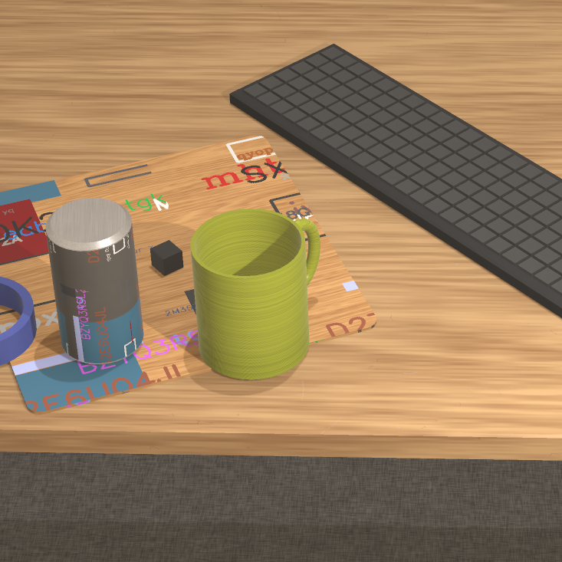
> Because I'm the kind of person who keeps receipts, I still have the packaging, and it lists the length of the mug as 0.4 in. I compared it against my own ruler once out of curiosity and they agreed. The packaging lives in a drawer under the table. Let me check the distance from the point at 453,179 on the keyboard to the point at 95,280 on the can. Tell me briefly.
Somewhere around 1.2ft.
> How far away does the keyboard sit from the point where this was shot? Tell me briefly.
Somewhere near 5.9ft.
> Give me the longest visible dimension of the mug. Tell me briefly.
That 0.4 in doesn't fit this picture. I'd estimate 0.4ft.
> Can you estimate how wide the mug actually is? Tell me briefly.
Just about 0.3ft.
